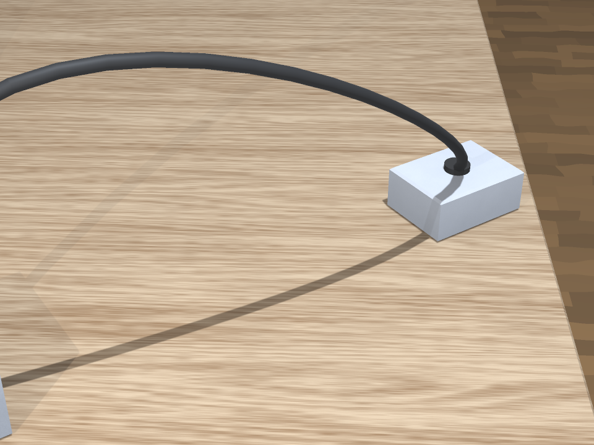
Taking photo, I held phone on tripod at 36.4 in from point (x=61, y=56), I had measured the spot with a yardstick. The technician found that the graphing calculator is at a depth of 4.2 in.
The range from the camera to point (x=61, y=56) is 36.4 in.
